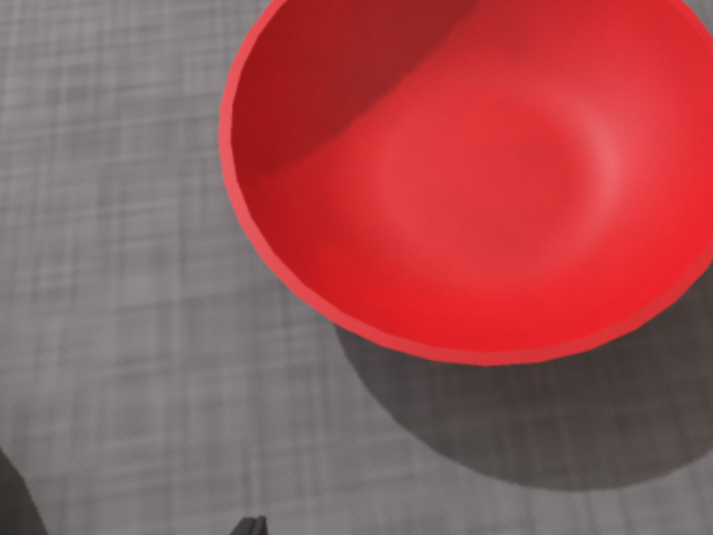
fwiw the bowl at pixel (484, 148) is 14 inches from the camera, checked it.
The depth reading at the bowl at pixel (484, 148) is 14 inches.
